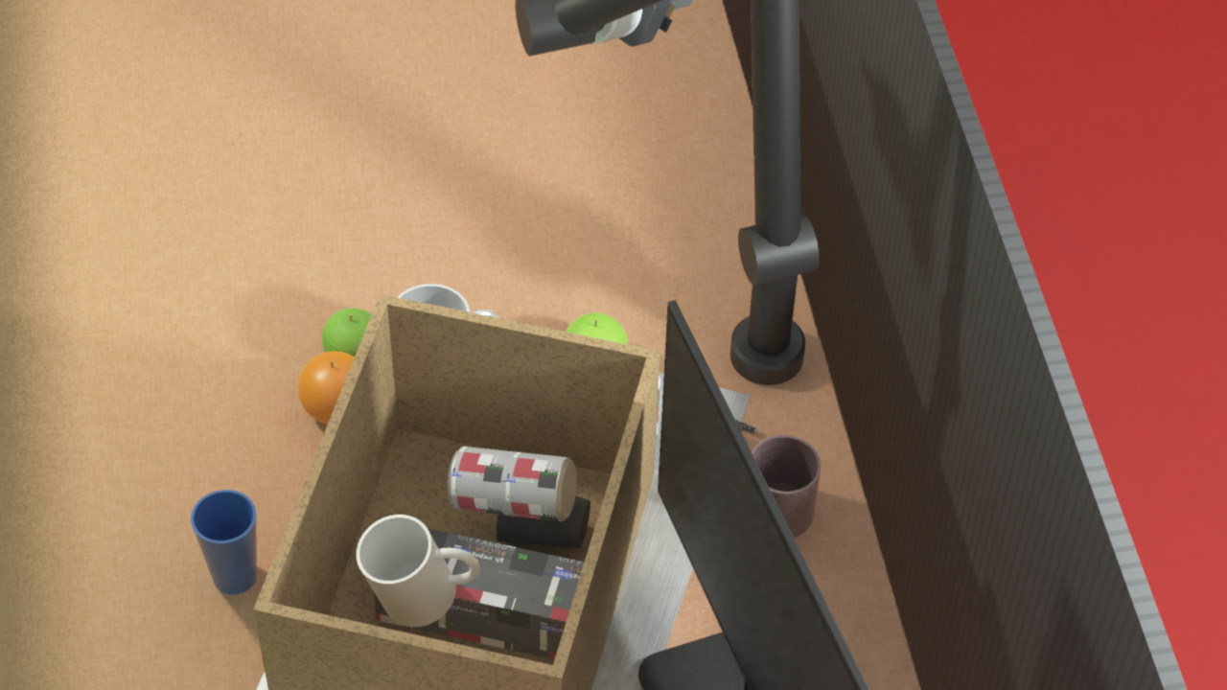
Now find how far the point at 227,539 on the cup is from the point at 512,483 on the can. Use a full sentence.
As the crow flies, the point at 512,483 on the can to the point at 227,539 on the cup is 0.32 meters.
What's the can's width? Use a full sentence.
Edge to edge, the can spans 0.06 meters.
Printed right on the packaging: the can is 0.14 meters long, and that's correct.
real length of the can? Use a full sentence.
Along its longest axis, the can measures 0.14 meters.
